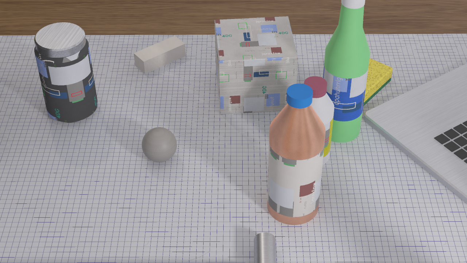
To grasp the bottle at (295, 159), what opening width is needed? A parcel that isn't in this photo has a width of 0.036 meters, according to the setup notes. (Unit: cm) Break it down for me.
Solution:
Distance from the camera ≈ 94.9 cm
Opposite edges: (268, 153), (323, 155)
Size in the image = √((323 - 268)² + (155 - 153)²) = 55 px
Focal length ≈ 780 px
Real size = distance from the camera · size in the image / focal length = 94.9 · 55 / 780 = 6.7 cm
